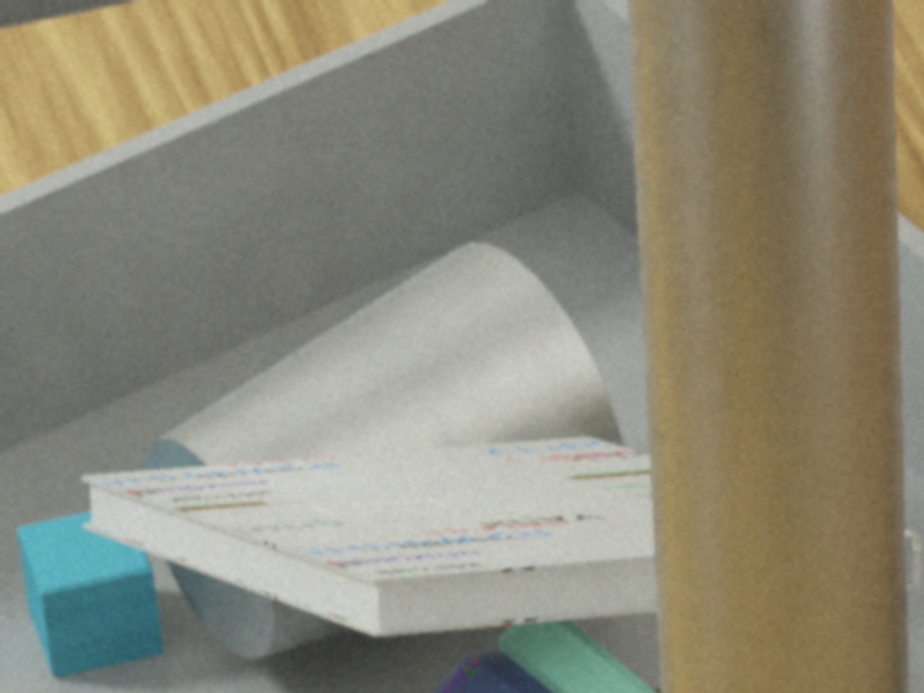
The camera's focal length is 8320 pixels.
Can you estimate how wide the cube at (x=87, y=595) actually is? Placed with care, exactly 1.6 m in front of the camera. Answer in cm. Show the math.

Depth = 160.0 cm (as stated)
Endpoints: (29, 603), (152, 577)
Size in pixels = √((152 − 29)² + (603 − 577)²) = 126 px
Physical size = depth × size in pixels ÷ focal length = 160.0 × 126 ÷ 8320 = 2.4 cm
